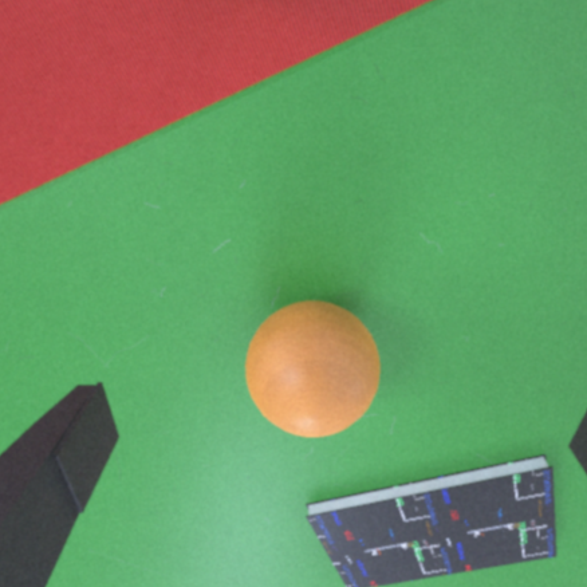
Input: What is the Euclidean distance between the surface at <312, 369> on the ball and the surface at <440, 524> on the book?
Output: Around 22.7 centimetres
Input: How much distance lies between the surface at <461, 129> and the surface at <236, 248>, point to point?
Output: Around 11.7 centimetres
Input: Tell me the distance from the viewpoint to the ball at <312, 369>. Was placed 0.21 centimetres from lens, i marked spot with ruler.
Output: Roughly 17.6 centimetres. The 0.21 centimetres figure must have the wrong number or unit.
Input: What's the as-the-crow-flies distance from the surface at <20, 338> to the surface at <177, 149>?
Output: Around 15 centimetres
